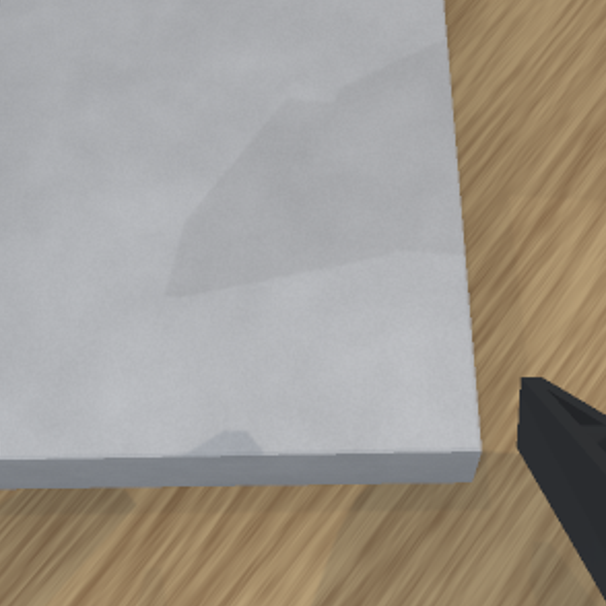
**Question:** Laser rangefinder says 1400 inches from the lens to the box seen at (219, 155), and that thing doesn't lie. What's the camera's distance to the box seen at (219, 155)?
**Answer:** It looks closer to 10.2 inches, so I'd double-check that 1400 inches.

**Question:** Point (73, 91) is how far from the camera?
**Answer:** Approx. 10.7 inches

